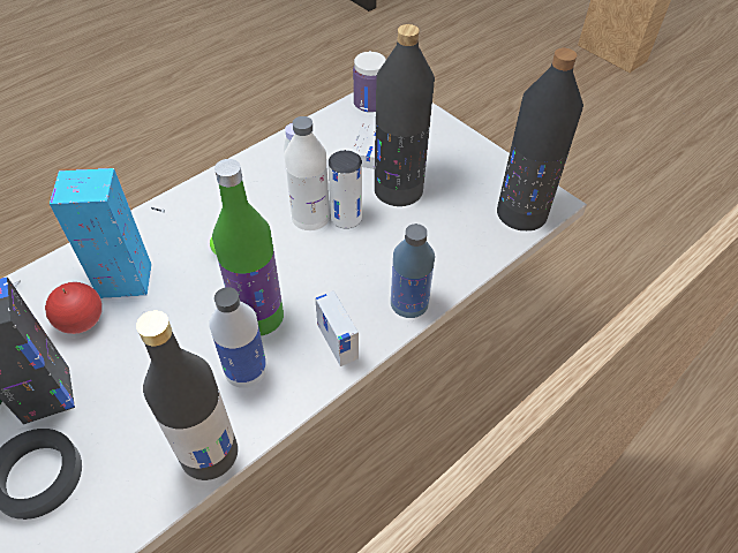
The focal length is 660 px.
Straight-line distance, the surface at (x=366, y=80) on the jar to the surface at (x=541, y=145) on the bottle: 41.8 centimetres.
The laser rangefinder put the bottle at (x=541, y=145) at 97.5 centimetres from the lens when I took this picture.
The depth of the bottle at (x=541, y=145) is 97.5 centimetres.
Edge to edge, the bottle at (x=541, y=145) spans 8.7 centimetres.
